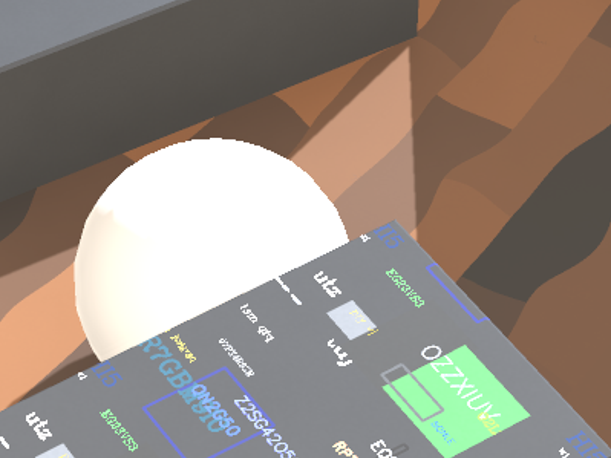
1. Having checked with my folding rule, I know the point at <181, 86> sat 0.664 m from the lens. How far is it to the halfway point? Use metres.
0.332 m
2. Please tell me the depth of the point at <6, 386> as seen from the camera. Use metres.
0.623 m
